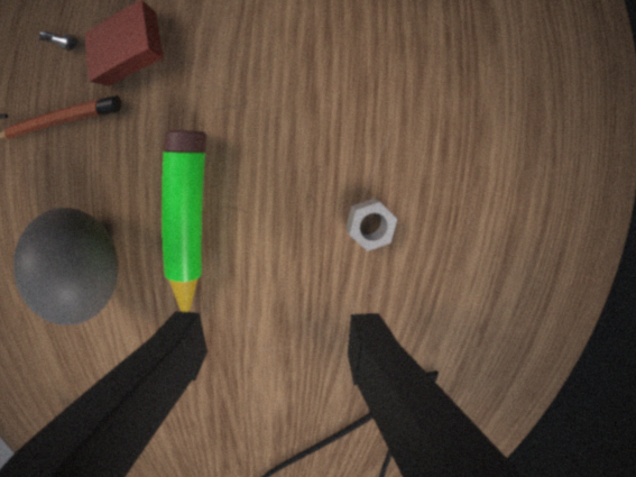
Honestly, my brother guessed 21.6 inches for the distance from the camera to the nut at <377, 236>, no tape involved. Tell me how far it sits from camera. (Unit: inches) 5 inches
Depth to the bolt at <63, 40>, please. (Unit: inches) 3.1 inches
